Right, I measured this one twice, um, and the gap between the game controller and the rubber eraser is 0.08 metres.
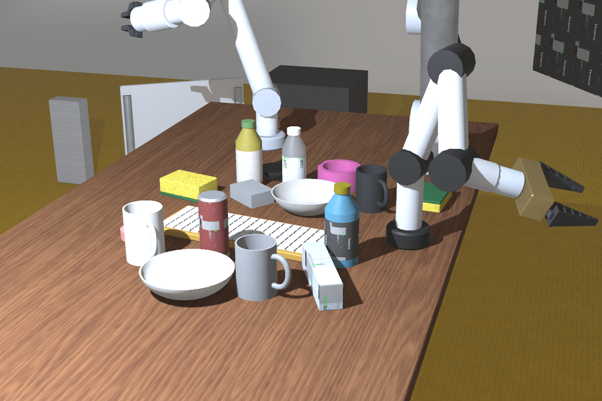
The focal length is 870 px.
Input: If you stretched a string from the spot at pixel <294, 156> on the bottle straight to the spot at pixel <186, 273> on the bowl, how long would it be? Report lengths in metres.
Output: 0.46 metres
